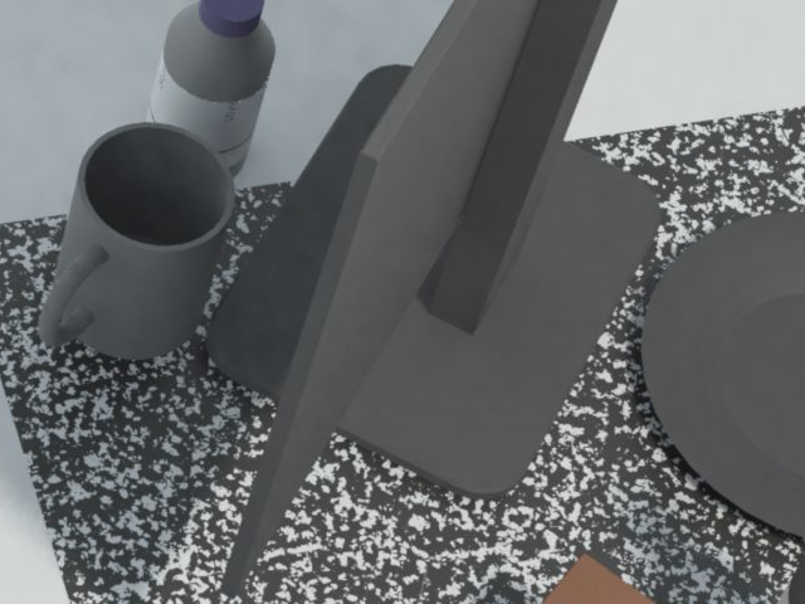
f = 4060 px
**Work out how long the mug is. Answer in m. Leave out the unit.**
0.12

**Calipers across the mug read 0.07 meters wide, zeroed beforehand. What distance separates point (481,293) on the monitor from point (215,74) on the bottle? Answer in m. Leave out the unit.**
0.16

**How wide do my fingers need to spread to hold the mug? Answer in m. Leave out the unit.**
0.07

